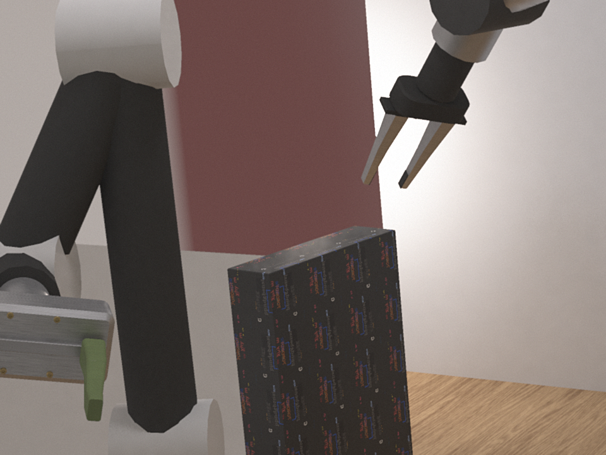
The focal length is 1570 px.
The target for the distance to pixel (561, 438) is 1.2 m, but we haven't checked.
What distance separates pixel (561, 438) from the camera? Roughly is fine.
Around 1.8 m
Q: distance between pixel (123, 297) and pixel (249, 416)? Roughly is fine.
Around 0.3 m
